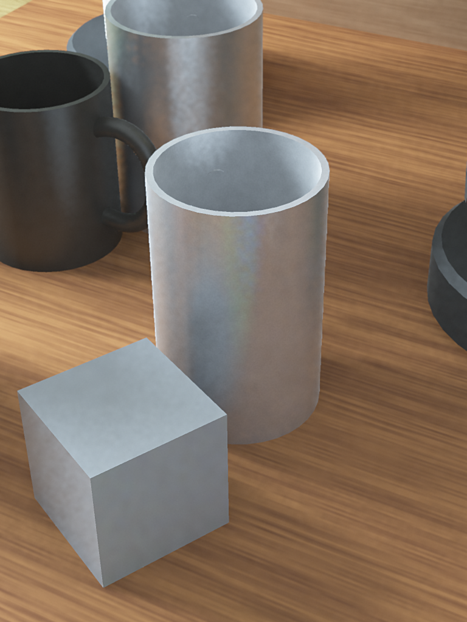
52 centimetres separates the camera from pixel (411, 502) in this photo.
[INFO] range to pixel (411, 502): 52 centimetres
